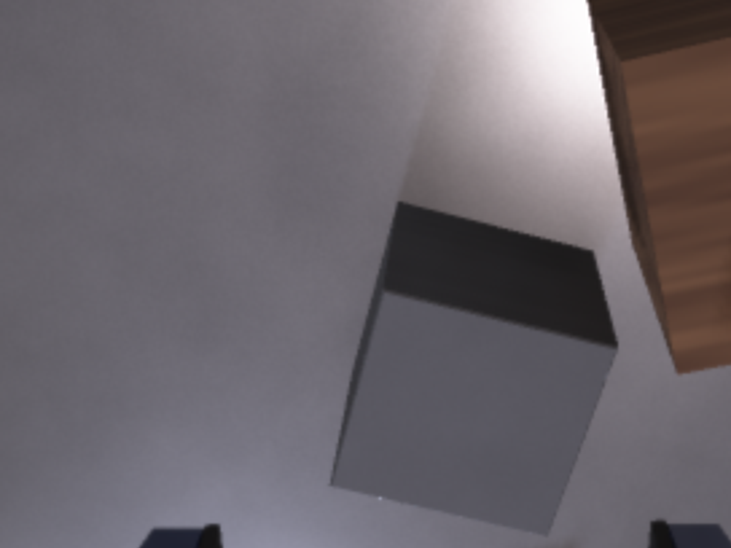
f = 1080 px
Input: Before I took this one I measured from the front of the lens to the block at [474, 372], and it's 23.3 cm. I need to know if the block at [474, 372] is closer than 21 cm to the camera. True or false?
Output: false
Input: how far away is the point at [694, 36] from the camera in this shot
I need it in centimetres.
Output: 19.1 cm
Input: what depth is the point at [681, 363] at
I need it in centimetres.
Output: 21.2 cm
